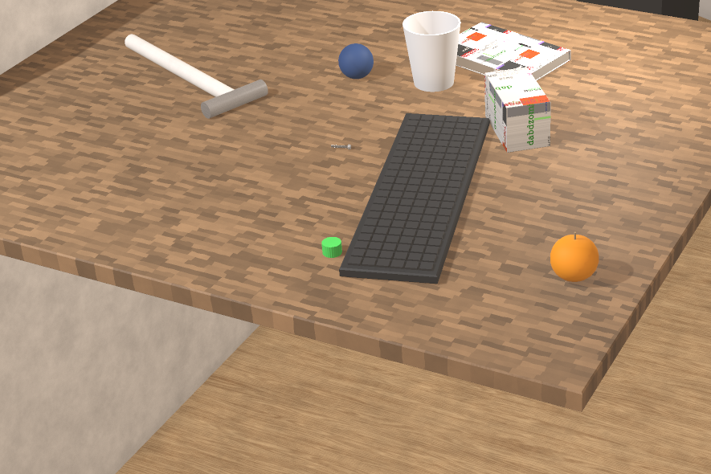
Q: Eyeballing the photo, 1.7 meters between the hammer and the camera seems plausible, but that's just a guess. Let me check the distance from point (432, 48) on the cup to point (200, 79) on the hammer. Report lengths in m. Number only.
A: 0.4
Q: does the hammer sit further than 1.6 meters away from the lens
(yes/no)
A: Yes.
